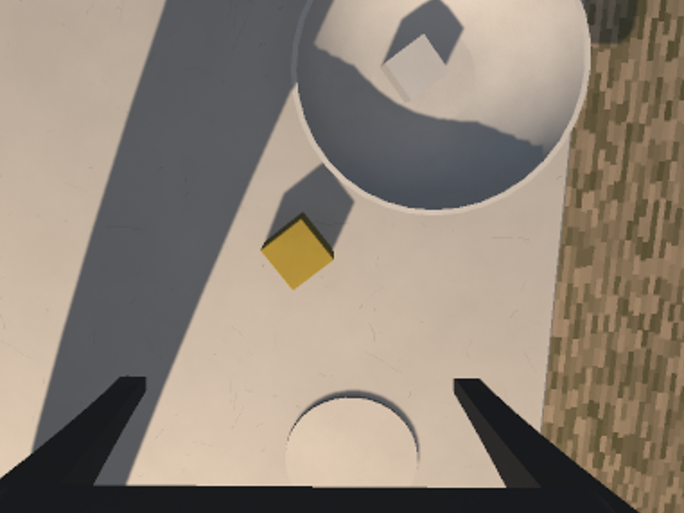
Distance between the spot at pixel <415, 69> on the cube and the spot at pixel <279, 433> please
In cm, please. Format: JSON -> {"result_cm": 25.7}
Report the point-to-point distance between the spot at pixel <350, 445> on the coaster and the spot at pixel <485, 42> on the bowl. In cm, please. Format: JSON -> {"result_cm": 27.6}
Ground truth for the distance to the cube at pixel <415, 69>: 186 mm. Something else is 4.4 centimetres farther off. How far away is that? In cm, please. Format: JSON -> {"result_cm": 23}
